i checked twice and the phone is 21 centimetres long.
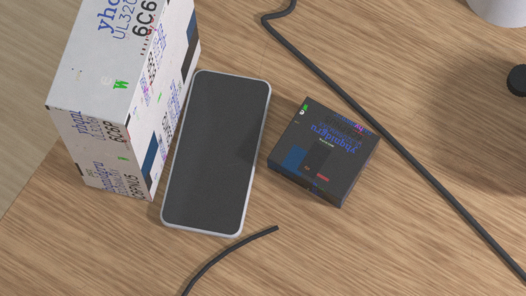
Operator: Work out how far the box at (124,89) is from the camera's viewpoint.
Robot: about 115.1 centimetres
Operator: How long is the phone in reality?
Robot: 21 centimetres
